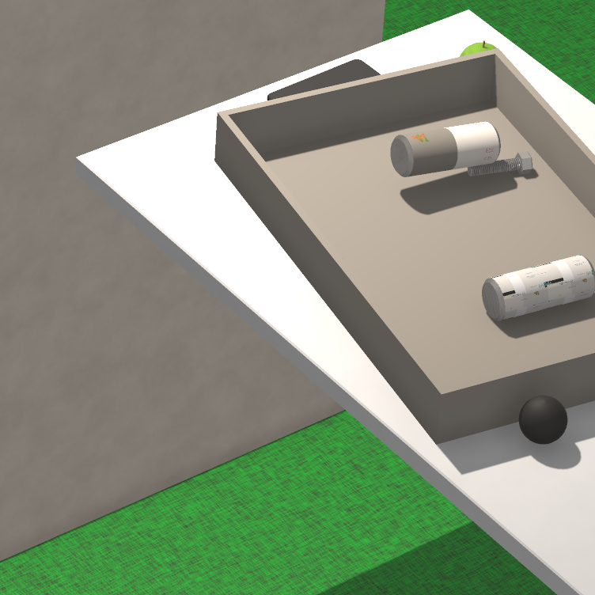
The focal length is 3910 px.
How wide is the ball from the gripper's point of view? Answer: 0.05 m
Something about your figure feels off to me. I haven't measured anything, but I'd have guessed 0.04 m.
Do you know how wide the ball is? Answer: 0.05 m
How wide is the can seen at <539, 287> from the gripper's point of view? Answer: 0.05 m
